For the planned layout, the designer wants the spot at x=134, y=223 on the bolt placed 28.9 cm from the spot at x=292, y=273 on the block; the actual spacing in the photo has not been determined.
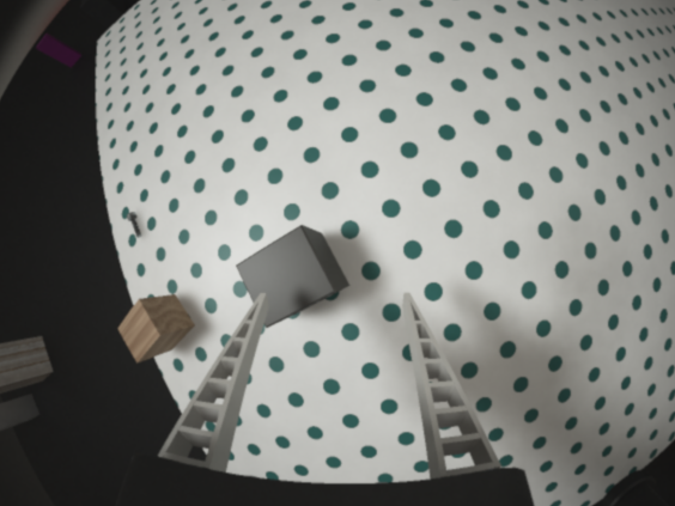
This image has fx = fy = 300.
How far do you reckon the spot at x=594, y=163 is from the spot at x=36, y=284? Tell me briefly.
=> ~255.7 cm
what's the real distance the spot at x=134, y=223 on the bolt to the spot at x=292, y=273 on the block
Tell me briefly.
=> I'd say 21.1 cm.
